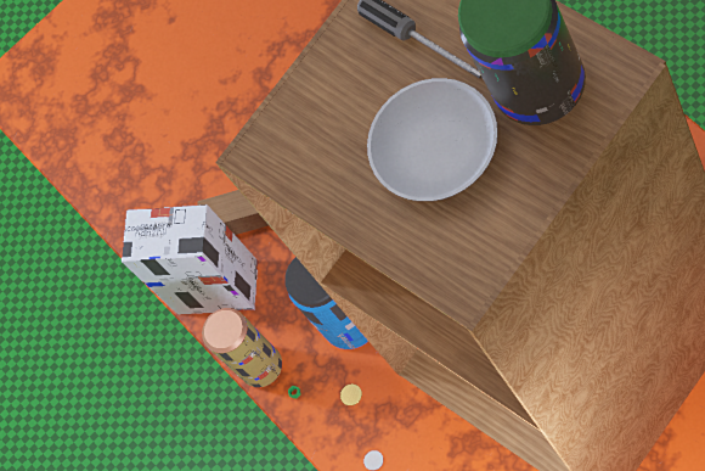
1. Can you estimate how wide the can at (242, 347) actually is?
0.05 m
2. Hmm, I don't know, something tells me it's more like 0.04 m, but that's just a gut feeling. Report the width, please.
0.05 m
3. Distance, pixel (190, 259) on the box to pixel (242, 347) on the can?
0.11 m
